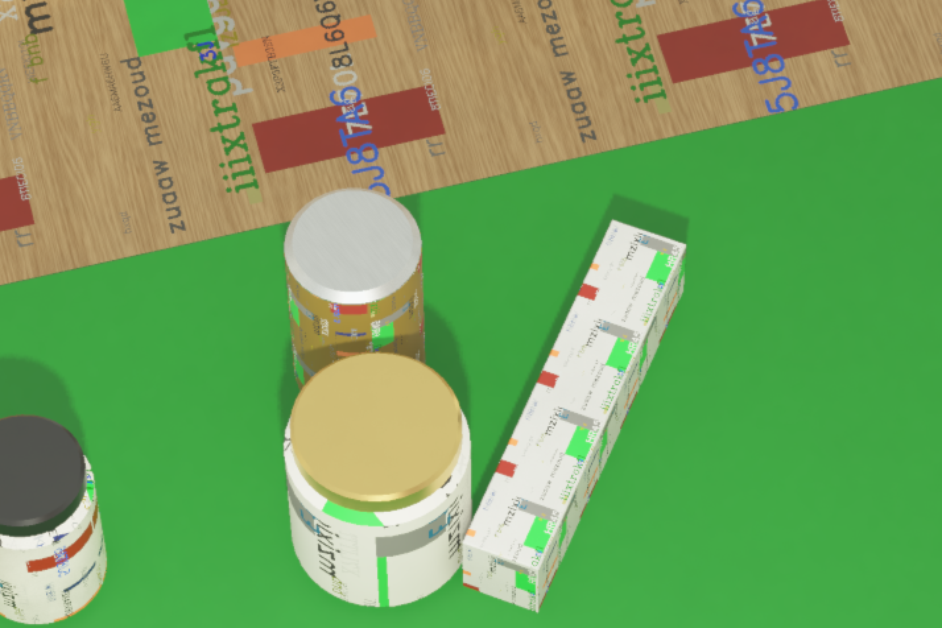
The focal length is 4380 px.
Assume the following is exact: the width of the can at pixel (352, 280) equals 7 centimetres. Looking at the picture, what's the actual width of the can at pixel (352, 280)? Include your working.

Actual size ≈ 7.0 cm (given)
There's nothing to calculate: the width is 7.0 cm.
